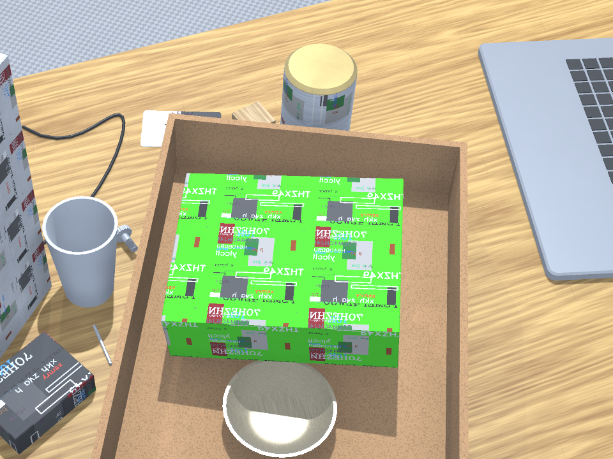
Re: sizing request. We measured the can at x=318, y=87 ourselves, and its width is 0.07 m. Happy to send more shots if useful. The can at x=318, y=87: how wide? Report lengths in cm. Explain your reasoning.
Actual size ≈ 7.0 cm (given)
Answer: 7.0 cm
